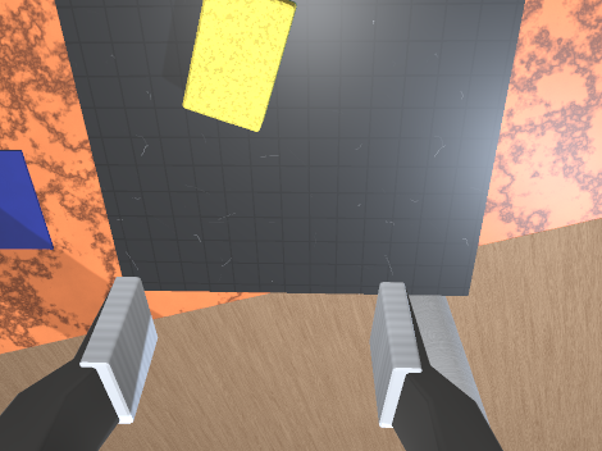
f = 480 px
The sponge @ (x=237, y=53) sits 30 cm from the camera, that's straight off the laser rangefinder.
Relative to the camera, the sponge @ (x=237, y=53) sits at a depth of 30 cm.
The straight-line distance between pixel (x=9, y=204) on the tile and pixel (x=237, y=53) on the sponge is 24 cm.
